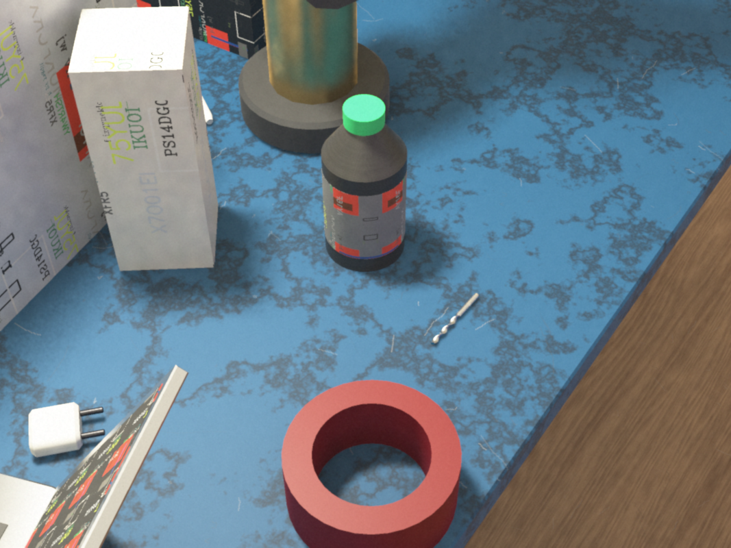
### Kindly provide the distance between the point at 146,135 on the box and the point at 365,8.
The Euclidean distance from the point at 146,135 on the box to the point at 365,8 measures 0.406 m.

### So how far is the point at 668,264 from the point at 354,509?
A string stretched from the point at 668,264 to the point at 354,509 would measure 1.207 m.

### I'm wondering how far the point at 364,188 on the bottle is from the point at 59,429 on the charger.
As the crow flies, the point at 59,429 on the charger to the point at 364,188 on the bottle is 0.269 m.

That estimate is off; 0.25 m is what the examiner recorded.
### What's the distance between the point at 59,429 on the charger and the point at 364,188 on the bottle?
Between the point at 59,429 on the charger and the point at 364,188 on the bottle, the distance is 0.25 m.

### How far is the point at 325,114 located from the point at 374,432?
A straight line from the point at 325,114 to the point at 374,432 would be 0.288 m long.

